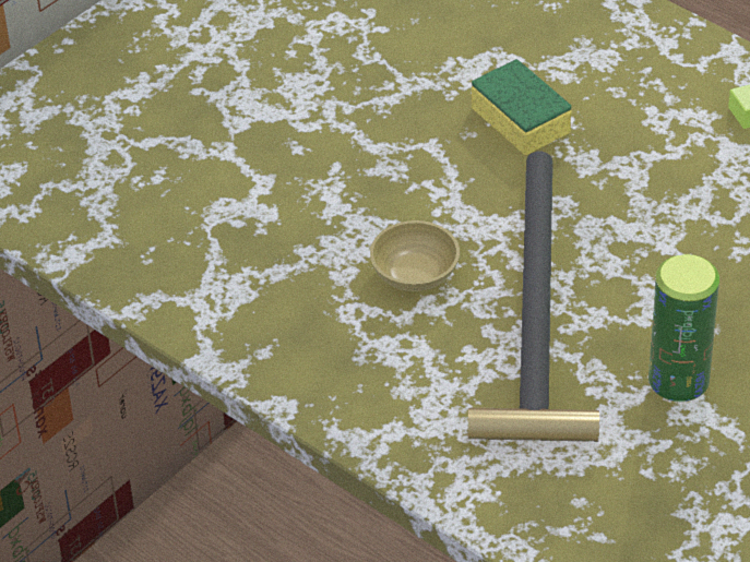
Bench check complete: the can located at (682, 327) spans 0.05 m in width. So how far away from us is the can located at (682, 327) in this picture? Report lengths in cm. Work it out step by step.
True size: about 5.0 cm (as stated)
Endpoints: (652, 325), (714, 330)
Size in the image = sqrt((714 - 652)^2 + (330 - 325)^2) = 62 px
Focal length: about 2500 px
Depth = focal length * true size / size in the image = 2500 * 5.0 / 62 = 201.6 cm
